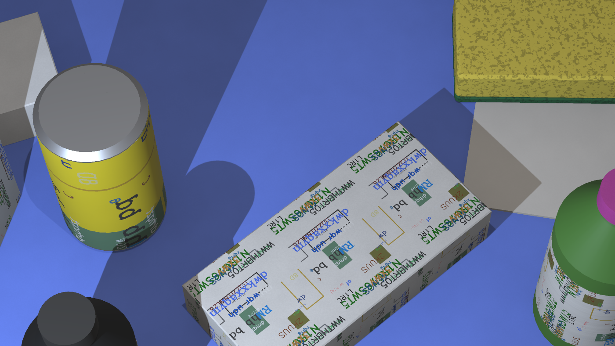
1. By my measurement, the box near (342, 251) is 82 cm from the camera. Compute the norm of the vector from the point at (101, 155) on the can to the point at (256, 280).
Approximately 11 cm.
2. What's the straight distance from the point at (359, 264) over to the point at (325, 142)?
Approximately 10.2 cm.
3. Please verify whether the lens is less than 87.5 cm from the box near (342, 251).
Yes.
